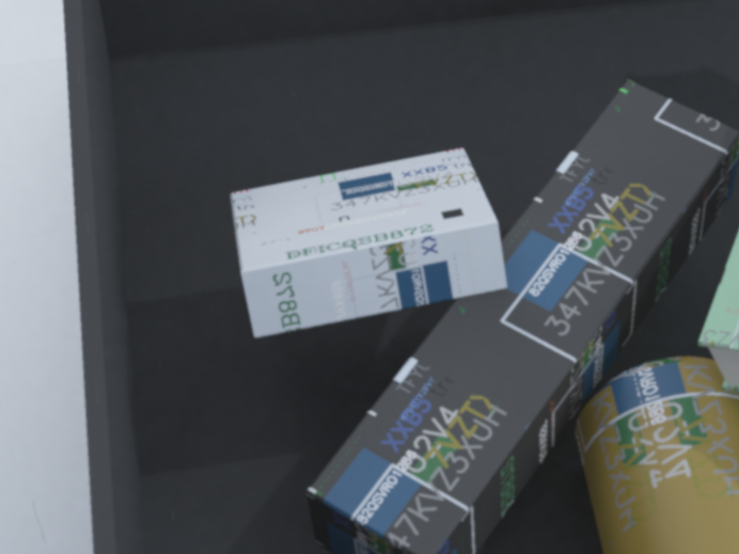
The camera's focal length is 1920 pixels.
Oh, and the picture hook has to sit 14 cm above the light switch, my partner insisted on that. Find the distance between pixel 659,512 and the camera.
about 58.8 cm
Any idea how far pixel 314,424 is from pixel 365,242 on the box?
about 8.7 cm
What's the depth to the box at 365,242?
about 62 cm
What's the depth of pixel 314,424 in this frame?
about 67.7 cm
